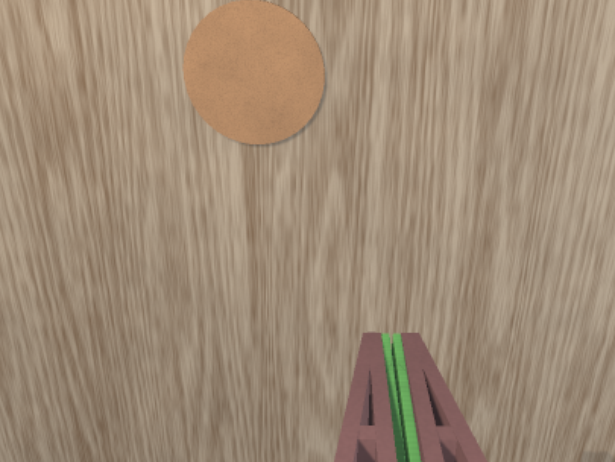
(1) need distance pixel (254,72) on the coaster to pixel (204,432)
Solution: Around 292 mm.
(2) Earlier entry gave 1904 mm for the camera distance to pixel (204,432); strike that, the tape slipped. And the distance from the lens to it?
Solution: Around 458 mm.
